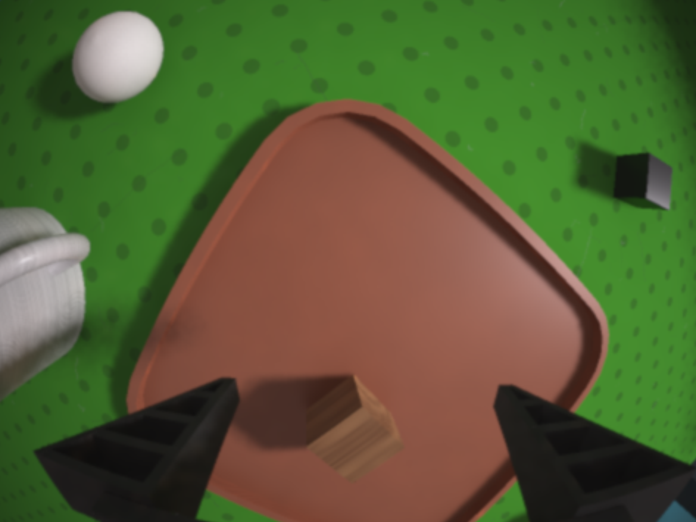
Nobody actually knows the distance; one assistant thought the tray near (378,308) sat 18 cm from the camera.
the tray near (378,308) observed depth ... 16 cm
